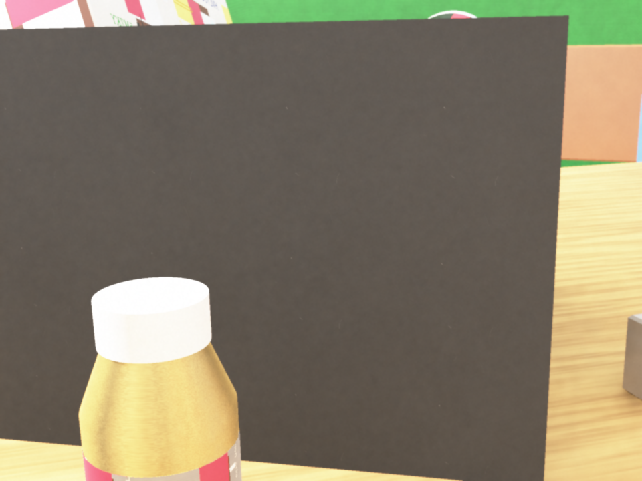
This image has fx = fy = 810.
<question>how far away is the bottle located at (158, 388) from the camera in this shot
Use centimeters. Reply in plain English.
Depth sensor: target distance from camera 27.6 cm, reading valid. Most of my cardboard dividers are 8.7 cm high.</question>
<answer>The distance from the camera to the bottle located at (158, 388) is 27.6 cm.</answer>
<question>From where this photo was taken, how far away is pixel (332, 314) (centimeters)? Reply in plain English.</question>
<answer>Pixel (332, 314) has a depth from the camera of 41.3 cm.</answer>
